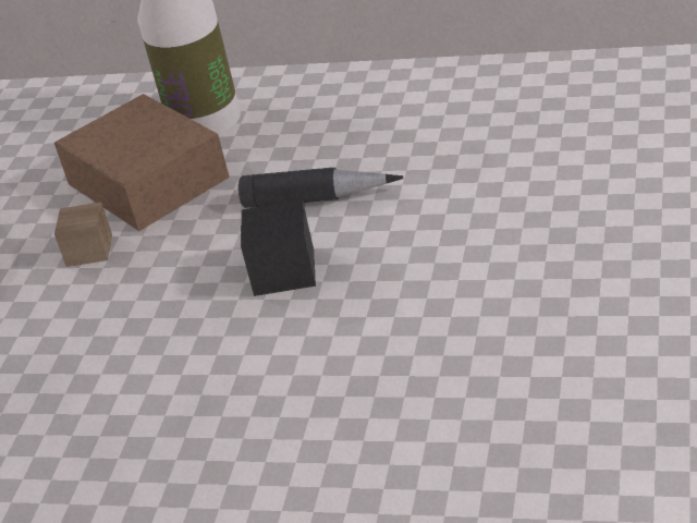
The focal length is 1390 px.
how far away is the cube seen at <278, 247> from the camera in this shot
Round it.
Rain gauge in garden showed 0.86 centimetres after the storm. 69 centimetres
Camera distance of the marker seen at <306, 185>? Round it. 76 centimetres
